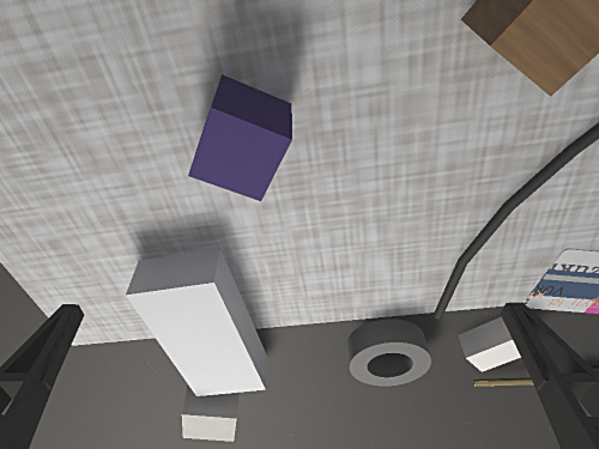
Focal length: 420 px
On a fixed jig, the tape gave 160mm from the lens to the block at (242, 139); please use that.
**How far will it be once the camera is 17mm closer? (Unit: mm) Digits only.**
143

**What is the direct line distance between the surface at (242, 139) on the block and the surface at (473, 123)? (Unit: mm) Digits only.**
107

